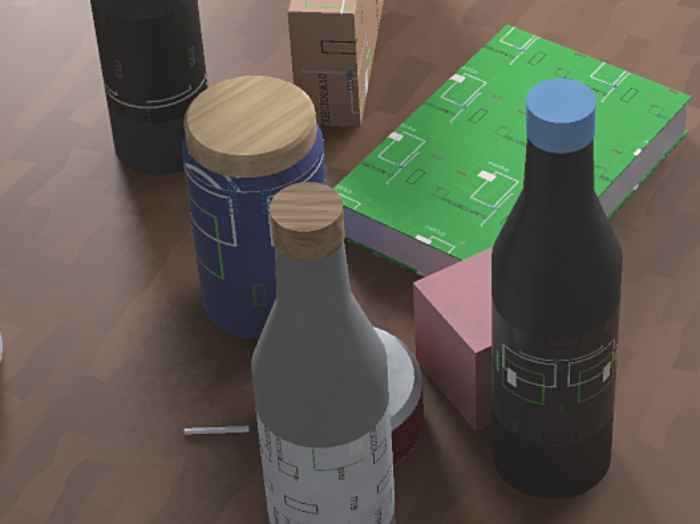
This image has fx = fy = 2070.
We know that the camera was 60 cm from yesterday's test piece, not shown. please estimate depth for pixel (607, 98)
Approx. 120.3 cm

